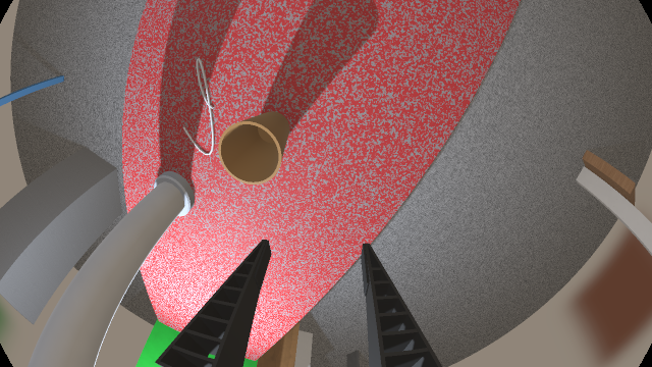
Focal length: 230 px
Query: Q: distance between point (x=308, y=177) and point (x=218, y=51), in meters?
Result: 0.231m
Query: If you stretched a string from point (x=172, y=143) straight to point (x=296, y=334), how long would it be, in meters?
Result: 1.541m
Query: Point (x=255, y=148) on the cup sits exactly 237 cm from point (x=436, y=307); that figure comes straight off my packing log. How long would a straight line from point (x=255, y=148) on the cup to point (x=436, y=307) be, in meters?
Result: 2.37m
